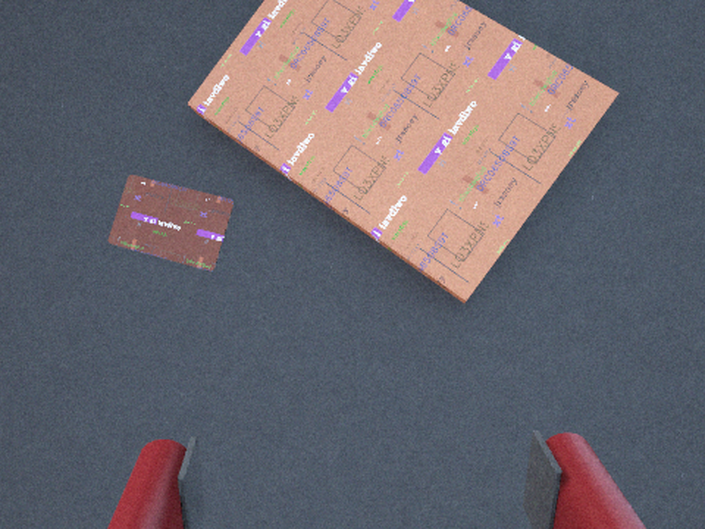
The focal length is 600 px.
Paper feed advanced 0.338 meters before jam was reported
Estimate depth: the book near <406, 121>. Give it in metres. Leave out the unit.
0.396
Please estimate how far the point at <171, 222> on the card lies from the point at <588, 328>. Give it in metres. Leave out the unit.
0.294
